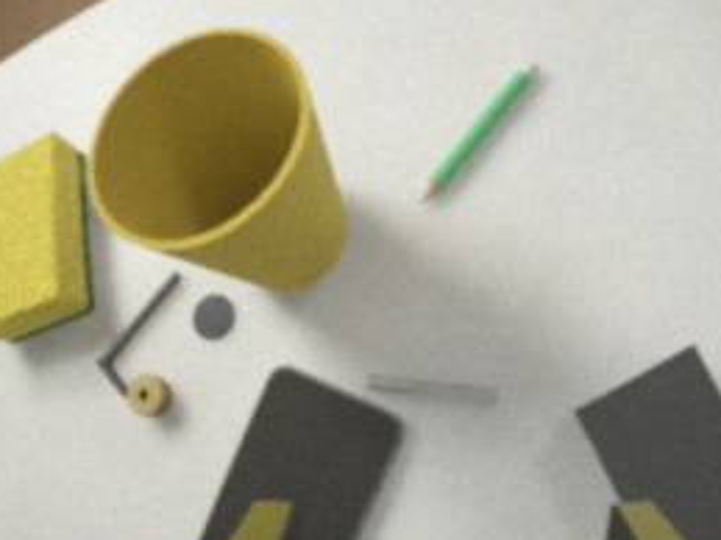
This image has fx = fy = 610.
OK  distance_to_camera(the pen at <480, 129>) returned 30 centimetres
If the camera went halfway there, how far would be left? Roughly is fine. That would be 15 centimetres.
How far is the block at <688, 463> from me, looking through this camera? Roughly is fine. 21 centimetres.
